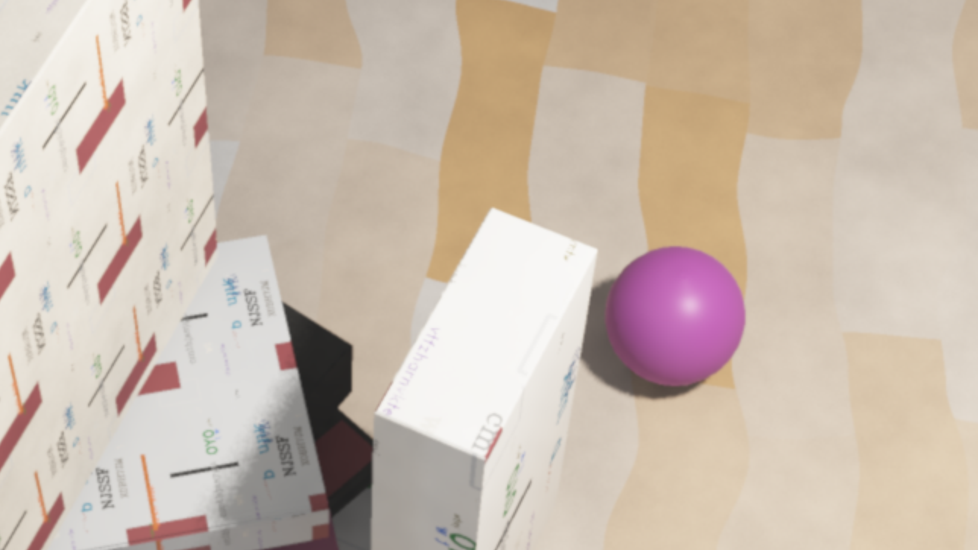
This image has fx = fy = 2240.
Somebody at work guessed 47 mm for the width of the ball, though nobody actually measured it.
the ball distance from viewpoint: 886 mm
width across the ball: 55 mm
